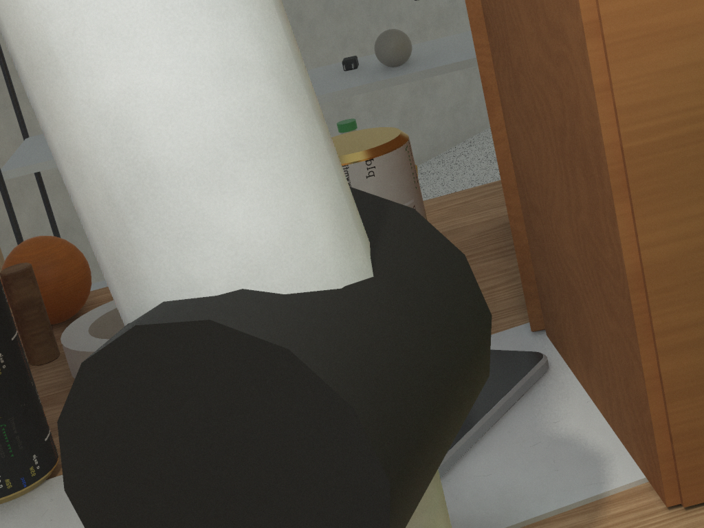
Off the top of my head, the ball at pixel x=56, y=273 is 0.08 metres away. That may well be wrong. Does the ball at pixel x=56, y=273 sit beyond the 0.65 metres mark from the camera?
yes
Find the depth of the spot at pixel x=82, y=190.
0.38 metres
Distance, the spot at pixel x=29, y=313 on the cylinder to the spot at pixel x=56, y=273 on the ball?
0.06 metres
